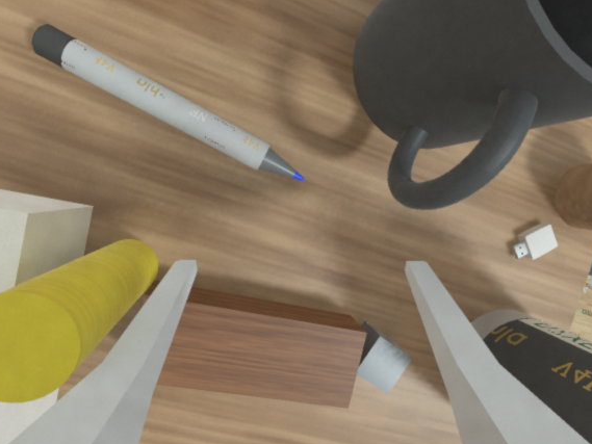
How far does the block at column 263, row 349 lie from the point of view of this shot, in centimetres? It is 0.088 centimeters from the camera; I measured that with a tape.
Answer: That 0.088 centimeters doesn't fit this picture. I'd estimate 15.8 centimeters.
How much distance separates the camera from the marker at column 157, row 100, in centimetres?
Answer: Looks like 15.2 centimeters.
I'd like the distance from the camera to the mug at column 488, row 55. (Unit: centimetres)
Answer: Roughly 9.6 centimeters.
